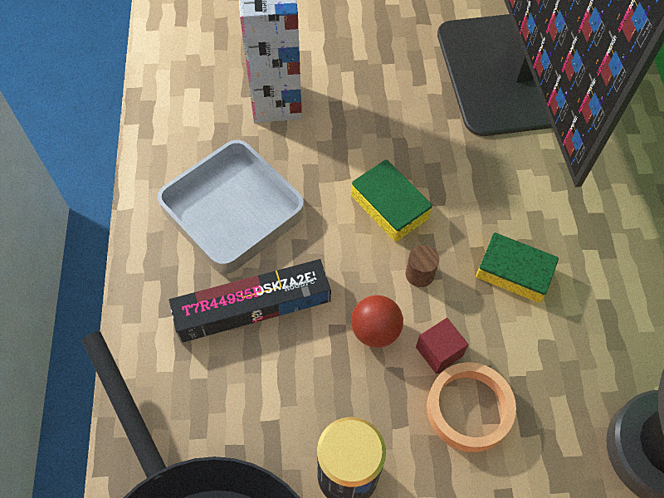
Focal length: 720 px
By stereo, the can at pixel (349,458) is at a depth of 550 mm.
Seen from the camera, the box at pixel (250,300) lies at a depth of 688 mm.
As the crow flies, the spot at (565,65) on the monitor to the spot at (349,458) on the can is 423 mm.
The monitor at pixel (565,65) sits 693 mm from the camera.
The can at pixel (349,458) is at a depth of 550 mm.
